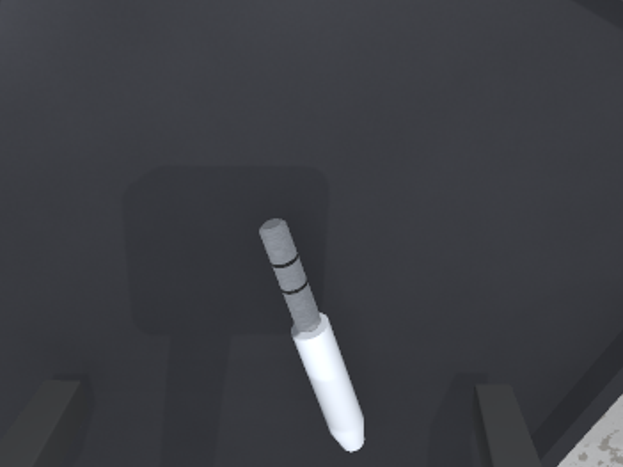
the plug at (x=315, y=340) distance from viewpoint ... 5.6in.
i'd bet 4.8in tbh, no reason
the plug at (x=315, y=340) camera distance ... 5.6in.
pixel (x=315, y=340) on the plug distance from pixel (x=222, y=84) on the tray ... 2.5in.
